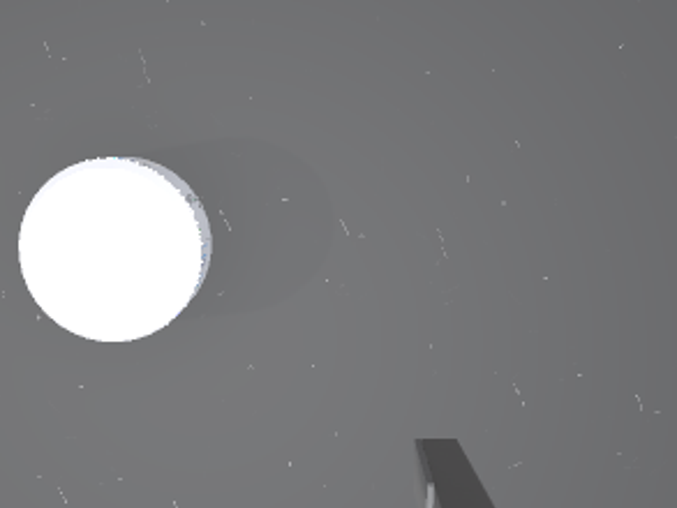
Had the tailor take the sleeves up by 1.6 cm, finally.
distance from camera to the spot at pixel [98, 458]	40 cm
